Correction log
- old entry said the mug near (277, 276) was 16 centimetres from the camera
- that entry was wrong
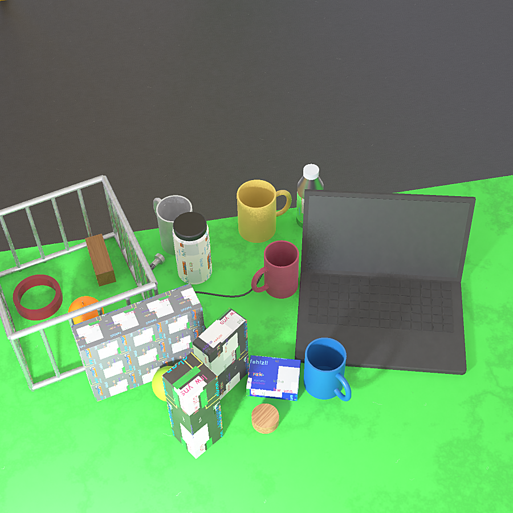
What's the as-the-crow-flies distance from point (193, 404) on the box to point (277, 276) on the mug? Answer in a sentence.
It's about 37 centimetres.

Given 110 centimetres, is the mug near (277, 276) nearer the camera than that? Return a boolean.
False

